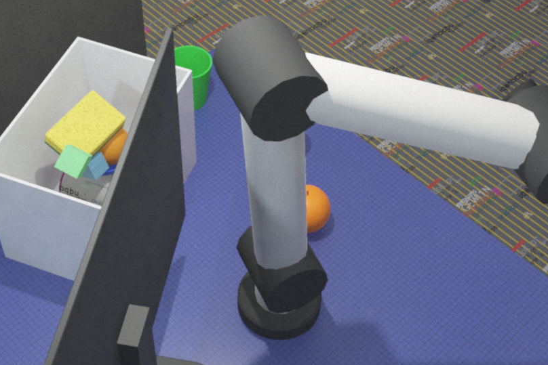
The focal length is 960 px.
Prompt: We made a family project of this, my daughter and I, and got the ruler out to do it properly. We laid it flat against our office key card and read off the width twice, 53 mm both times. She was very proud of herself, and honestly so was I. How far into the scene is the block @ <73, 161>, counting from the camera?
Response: roughly 1411 mm

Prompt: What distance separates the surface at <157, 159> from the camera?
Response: roughly 1200 mm

